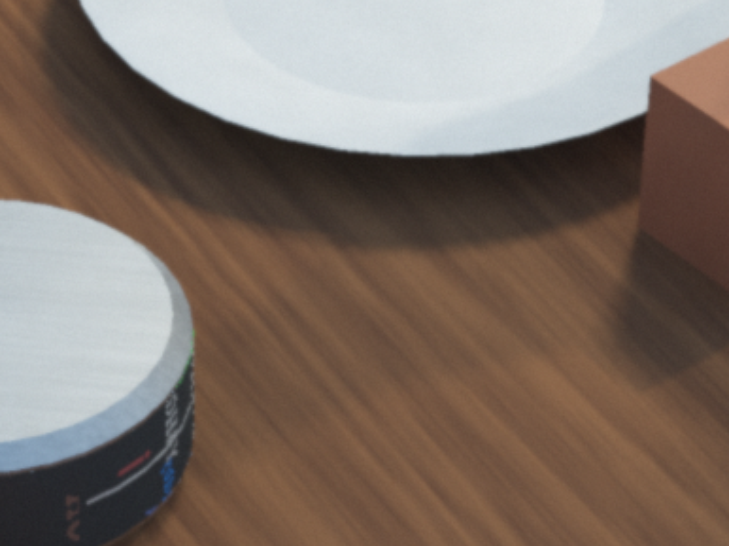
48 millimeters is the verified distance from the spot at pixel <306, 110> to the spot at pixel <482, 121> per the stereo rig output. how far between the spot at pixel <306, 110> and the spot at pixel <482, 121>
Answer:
48 millimeters
